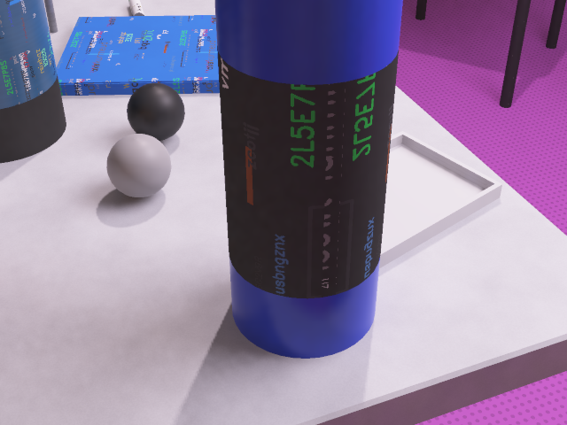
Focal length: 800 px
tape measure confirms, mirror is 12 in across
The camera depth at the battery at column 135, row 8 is 29 in.
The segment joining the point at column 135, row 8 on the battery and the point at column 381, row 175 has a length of 18 in.
